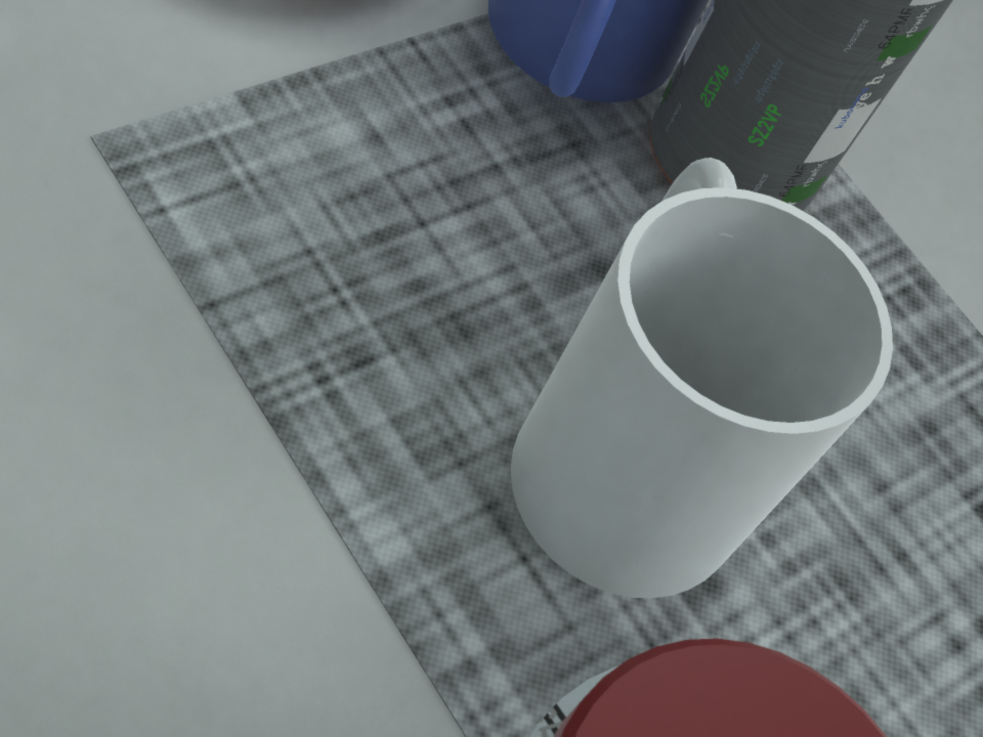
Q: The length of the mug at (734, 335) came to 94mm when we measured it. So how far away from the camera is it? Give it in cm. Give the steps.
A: Real span: about 9.4 cm, as given
Endpoints: (542, 548), (829, 228)
Span in the image = sqrt((829 - 542)^2 + (548 - 228)^2) = 430 px
Focal length: about 1510 px
Depth = focal length * real span / span in the image = 1510 * 9.4 / 430 = 33.0 cm
